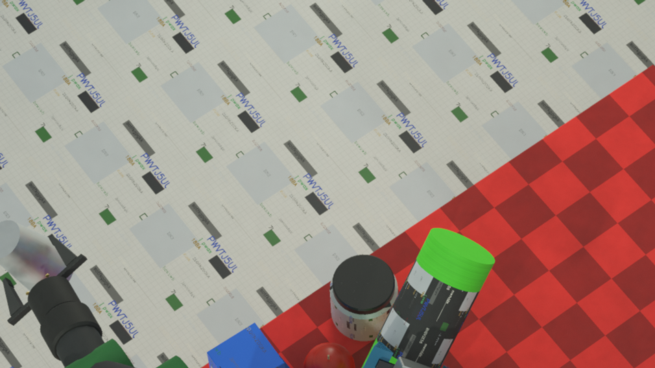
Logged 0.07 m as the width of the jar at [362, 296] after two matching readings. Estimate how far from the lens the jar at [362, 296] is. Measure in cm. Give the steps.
Real size ≈ 7.0 cm (your figure)
Opposite edges: (330, 281), (390, 310)
Size in pixels = √((390 − 330)² + (310 − 281)²) = 67 px
Focal length ≈ 2130 px
Depth = focal length × real size ÷ size in pixels = 2130 × 7.0 ÷ 67 = 222.5 cm
